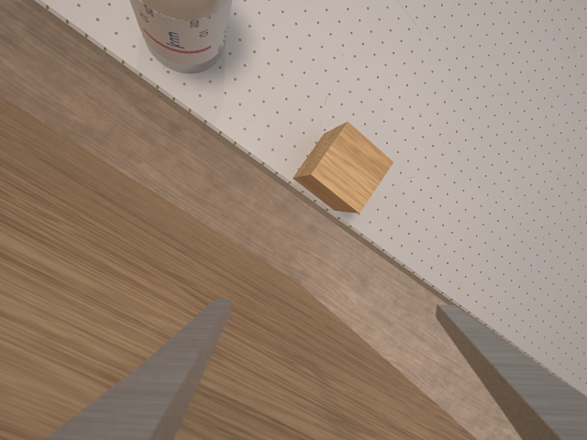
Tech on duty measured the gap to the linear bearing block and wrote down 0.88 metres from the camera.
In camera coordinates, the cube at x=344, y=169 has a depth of 0.208 metres.
